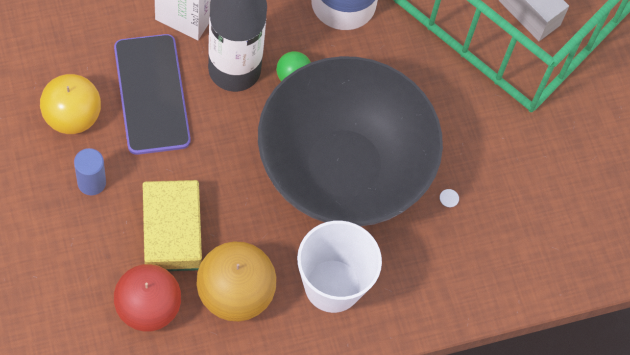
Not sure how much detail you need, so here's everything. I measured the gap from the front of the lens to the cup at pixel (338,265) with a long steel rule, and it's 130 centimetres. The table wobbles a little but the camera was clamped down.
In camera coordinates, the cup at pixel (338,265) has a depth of 130 centimetres.
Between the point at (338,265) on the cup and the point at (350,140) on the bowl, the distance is 12 centimetres.
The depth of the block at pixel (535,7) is 138 centimetres.
